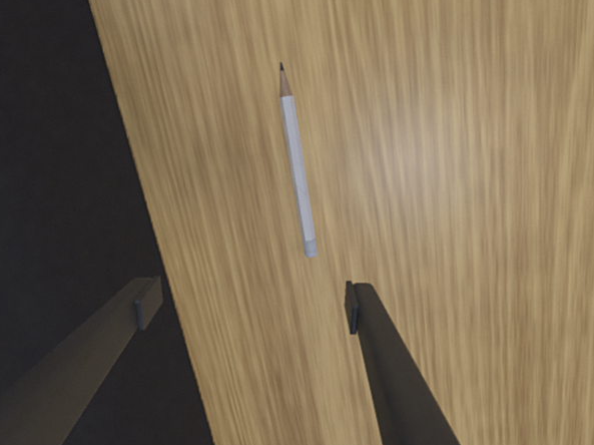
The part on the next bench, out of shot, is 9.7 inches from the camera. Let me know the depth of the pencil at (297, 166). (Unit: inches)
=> The pencil at (297, 166) sits about 9.6 inches away.
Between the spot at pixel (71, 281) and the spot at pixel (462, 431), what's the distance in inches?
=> Approximately 15.2 inches.
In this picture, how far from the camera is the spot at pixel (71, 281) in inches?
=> About 14.6 inches from the camera.
